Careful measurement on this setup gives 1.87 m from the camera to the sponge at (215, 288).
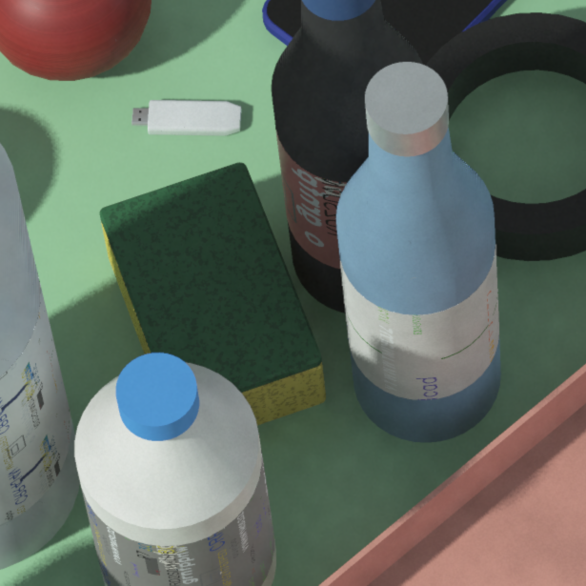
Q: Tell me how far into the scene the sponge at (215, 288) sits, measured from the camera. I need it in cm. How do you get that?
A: Depth = 187.0 cm (your figure)
There's nothing to calculate: the depth is 187.0 cm.
